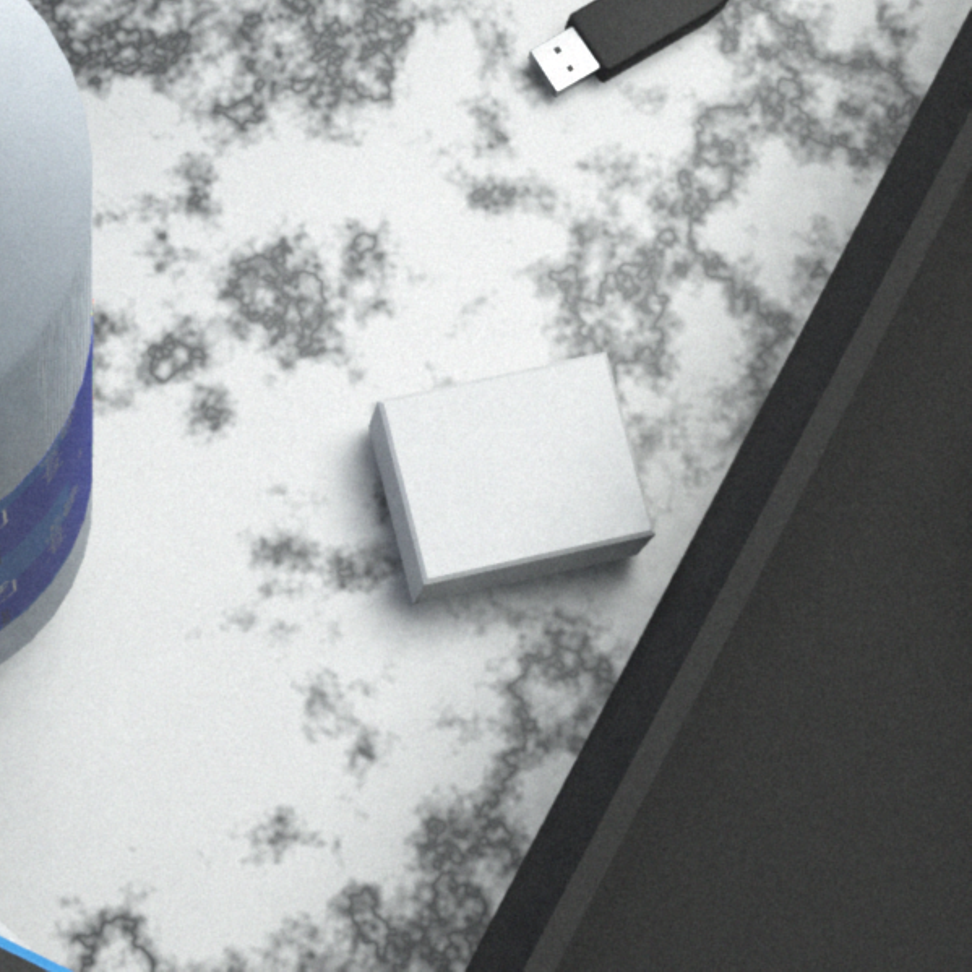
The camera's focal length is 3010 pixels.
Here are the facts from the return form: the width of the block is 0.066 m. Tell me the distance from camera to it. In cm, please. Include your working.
True size ≈ 6.6 cm (from the question)
Edges: (389, 503), (631, 450)
Size in the image = sqrt((631 - 389)^2 + (503 - 450)^2) = 248 px
Depth = focal length * true size / size in the image = 3010 * 6.6 / 248 = 80.1 cm
